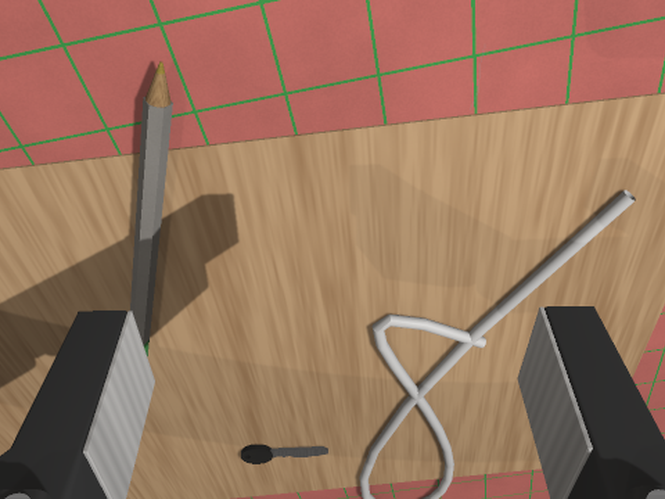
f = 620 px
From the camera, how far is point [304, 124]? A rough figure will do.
about 21 cm

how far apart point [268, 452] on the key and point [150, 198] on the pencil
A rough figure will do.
about 19 cm

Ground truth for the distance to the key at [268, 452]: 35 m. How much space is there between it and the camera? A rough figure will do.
It looks closer to 35 cm, so I'd double-check that 35 m.

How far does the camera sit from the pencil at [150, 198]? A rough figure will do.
about 21 cm

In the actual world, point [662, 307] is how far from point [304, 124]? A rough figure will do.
about 19 cm

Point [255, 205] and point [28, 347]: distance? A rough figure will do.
about 13 cm

